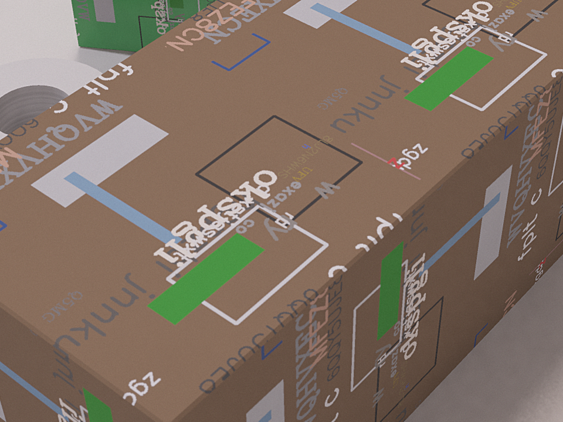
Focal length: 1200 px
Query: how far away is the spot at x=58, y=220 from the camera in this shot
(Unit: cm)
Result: Somewhere near 30.8 centimetres.
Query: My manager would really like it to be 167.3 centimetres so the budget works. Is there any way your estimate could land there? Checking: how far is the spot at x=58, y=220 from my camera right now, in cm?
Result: Its depth is about 30.8 centimetres.
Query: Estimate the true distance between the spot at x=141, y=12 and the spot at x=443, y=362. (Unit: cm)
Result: I'd say 21.3 centimetres.
